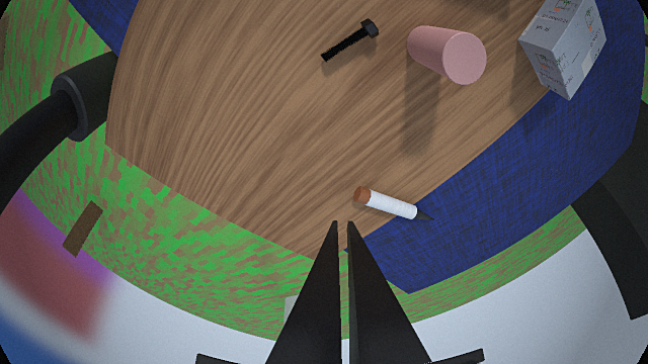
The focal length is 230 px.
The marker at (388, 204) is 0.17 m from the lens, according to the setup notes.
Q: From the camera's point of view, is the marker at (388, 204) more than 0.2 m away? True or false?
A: False.
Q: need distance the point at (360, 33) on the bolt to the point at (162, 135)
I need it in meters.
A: 0.15 m.
